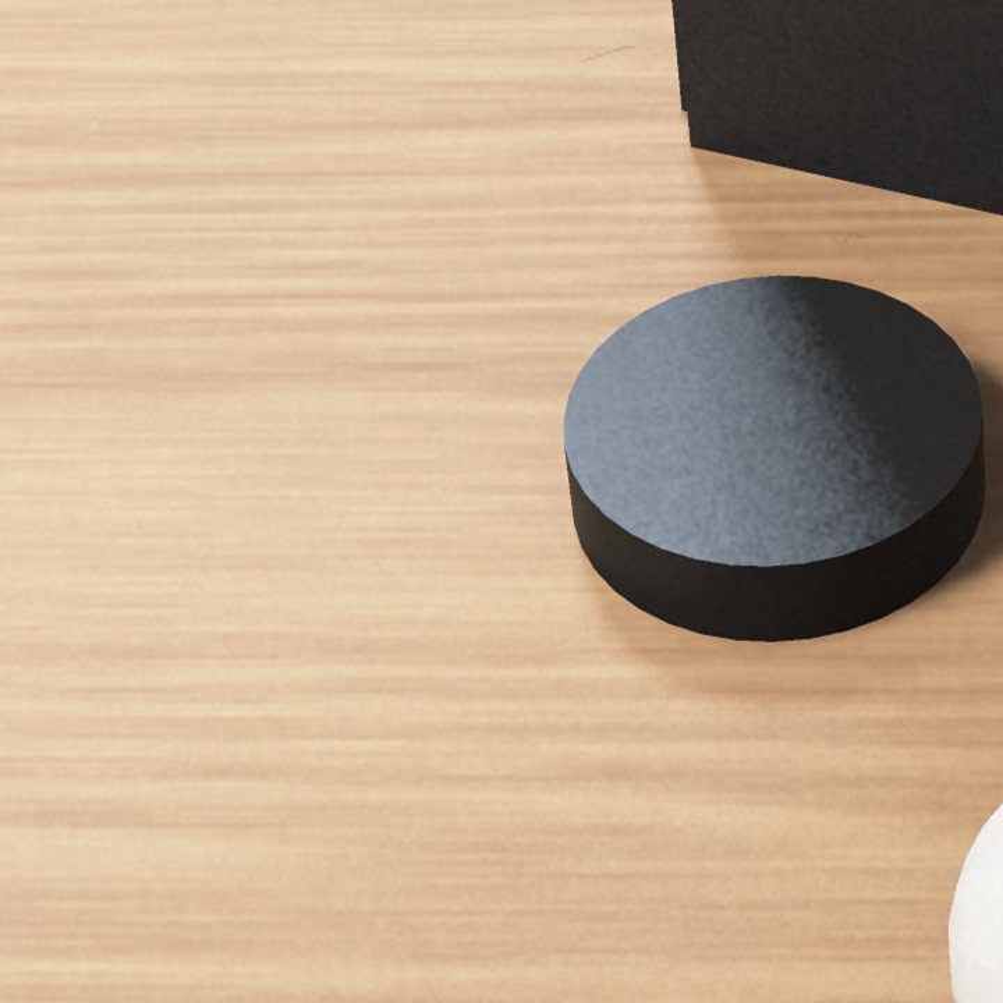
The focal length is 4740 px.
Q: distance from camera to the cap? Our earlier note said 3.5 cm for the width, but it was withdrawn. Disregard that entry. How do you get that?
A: Real span: about 4.4 cm
Opposite edges: (568, 476), (983, 441)
Span in the image = sqrt((983 - 568)^2 + (476 - 441)^2) = 416 px
Depth = focal length * real span / span in the image = 4740 * 4.4 / 416 = 50.1 cm
